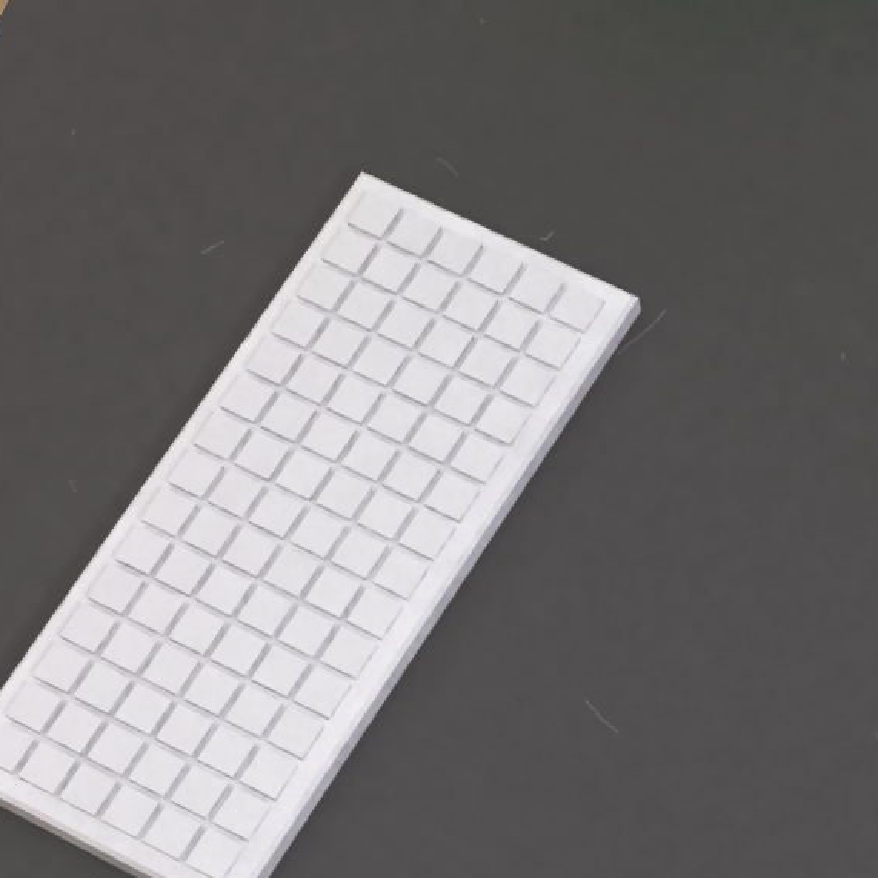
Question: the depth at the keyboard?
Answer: 5.4 feet

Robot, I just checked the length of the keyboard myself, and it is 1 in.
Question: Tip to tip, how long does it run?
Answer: I think there's been a mix-up: it looks like 1 foot, not 1 in.

